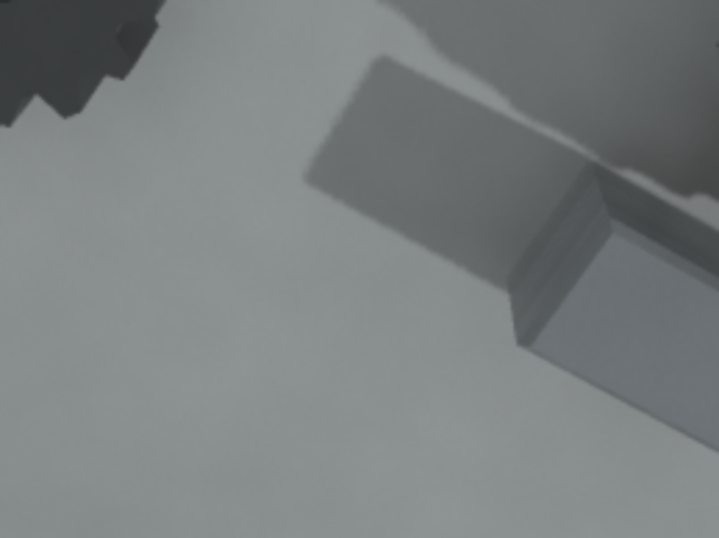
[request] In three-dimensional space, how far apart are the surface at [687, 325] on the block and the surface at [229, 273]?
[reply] ~2.7 in
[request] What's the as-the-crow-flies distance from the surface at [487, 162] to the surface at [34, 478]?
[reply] ~3.6 in
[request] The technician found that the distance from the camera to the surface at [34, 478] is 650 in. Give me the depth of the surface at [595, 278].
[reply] ~7.1 in
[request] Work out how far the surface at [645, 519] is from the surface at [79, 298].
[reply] ~3.9 in
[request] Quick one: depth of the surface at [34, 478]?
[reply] 650 in can't be right. It looks like about 8.9 in.
